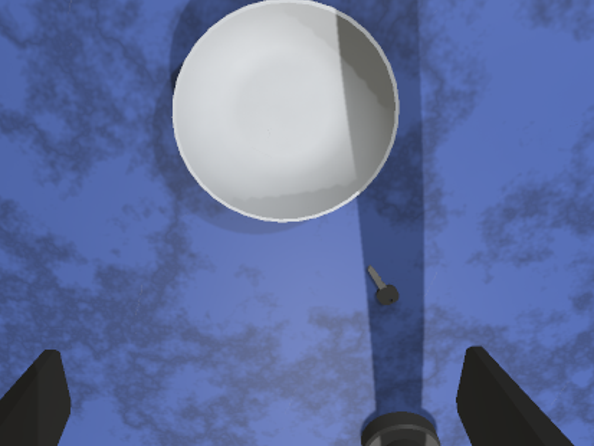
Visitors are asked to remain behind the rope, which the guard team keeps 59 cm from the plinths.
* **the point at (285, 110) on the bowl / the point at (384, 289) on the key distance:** 21.4 cm
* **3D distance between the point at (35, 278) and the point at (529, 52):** 51.7 cm
